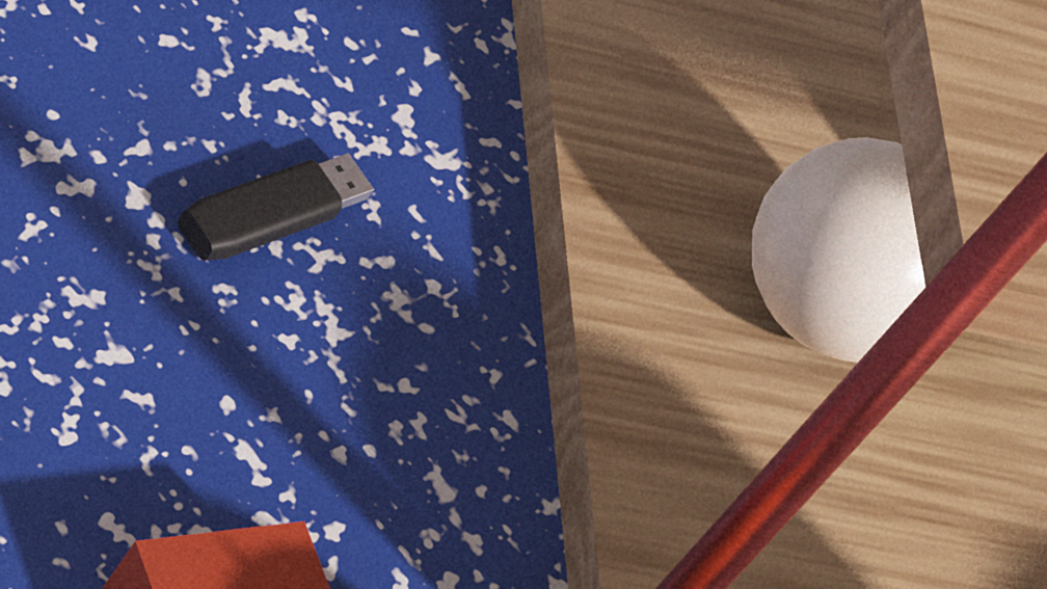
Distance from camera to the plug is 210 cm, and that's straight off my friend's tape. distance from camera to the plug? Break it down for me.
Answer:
Distance ≈ 210.0 cm, as given
So the depth is 210.0 cm.
